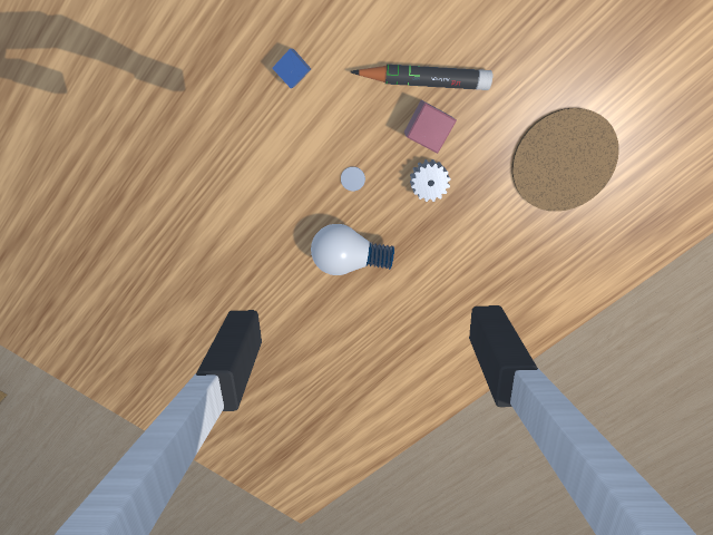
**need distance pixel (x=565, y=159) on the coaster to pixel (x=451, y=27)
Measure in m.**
approx. 0.165 metres

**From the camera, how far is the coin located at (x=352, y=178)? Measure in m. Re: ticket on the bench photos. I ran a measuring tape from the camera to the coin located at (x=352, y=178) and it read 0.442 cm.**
I think there's been a mix-up: it looks like 0.442 metres, not 0.442 cm.

